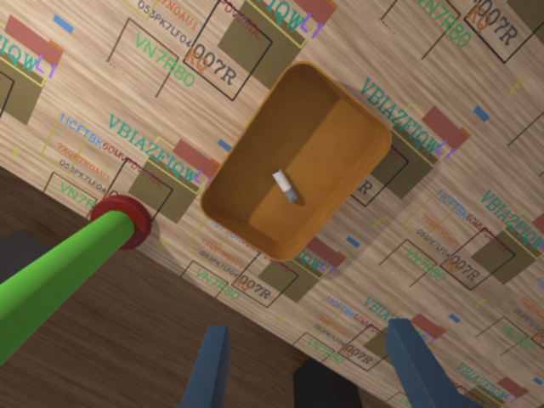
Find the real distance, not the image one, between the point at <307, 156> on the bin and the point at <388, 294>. approximately 11.4 inches
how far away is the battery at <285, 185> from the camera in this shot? approximately 15.9 inches
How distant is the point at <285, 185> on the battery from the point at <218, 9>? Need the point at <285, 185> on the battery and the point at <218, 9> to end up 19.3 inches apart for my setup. approximately 9.5 inches
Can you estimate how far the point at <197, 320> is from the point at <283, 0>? approximately 65.1 inches
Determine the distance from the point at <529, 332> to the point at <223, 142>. approximately 25.5 inches
